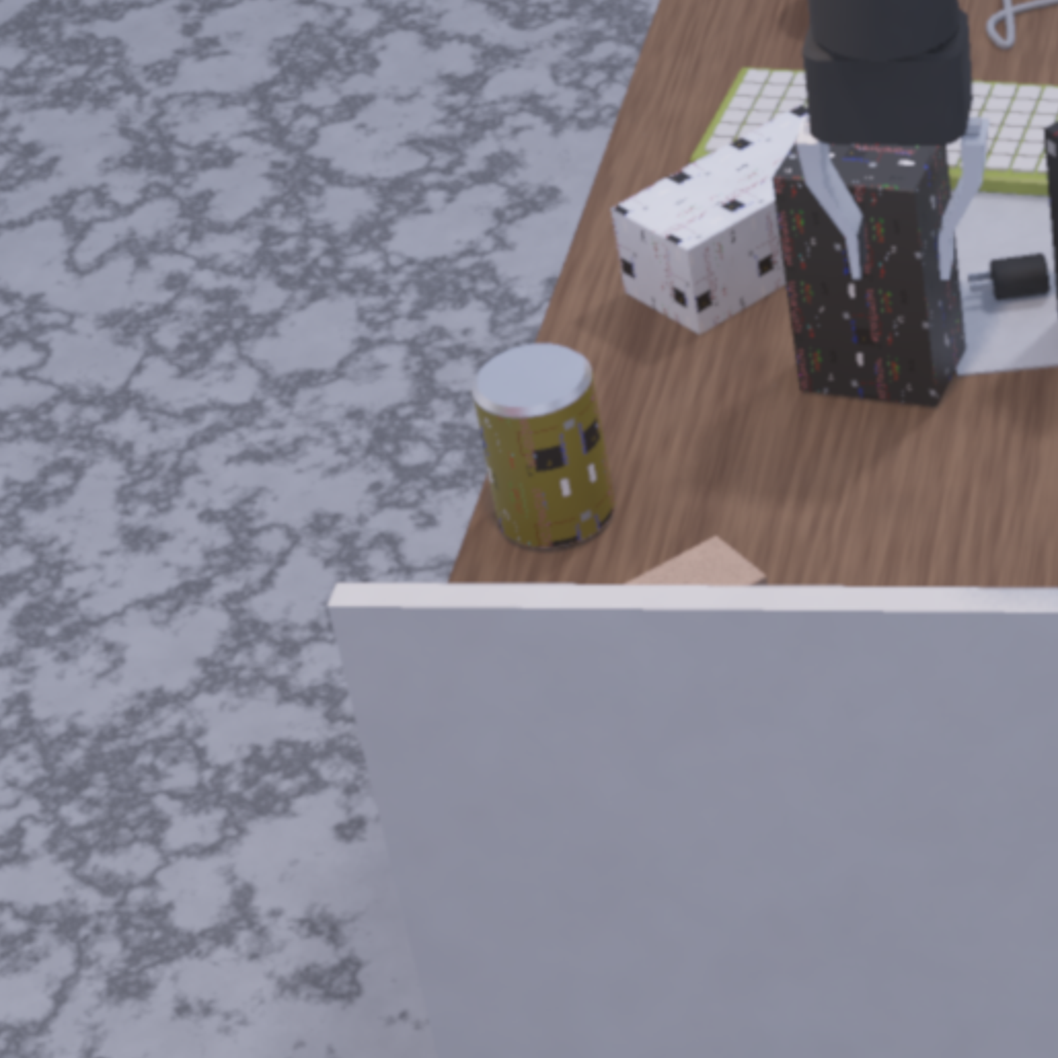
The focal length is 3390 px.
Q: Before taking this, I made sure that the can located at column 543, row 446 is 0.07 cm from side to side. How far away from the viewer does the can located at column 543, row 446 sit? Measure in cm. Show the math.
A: 0.07 cm can't be right, so I'll go by the picture.
Physical size: about 7.2 cm
Edges: (485, 458), (602, 434)
Apparent size = sqrt((602 - 485)^2 + (458 - 434)^2) = 119 px
Depth = focal length * physical size / apparent size = 3390 * 7.2 / 119 = 205.1 cm
